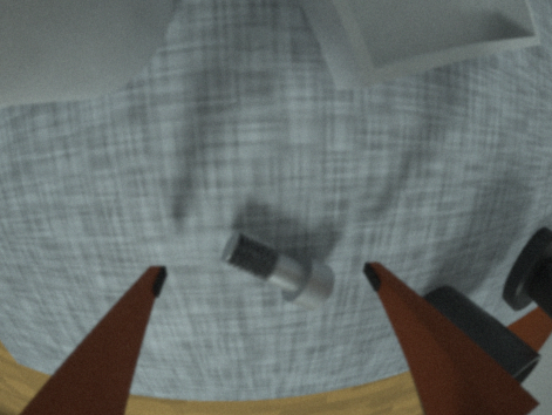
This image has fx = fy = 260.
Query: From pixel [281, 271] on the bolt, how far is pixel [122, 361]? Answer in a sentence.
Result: The vector from pixel [281, 271] on the bolt to pixel [122, 361] has a length of 2.9in.
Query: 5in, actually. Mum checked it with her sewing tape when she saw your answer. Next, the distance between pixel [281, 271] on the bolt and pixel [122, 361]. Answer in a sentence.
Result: Measured point to point, pixel [281, 271] on the bolt and pixel [122, 361] are 5in apart.
